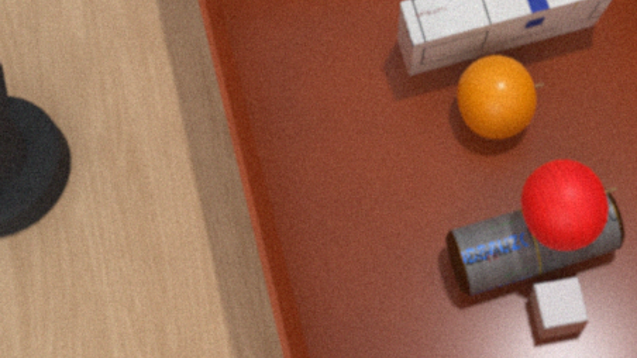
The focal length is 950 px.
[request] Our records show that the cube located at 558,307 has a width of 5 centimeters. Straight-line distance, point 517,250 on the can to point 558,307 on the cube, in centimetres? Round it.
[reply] 7
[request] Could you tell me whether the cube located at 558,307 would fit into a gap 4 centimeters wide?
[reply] No.
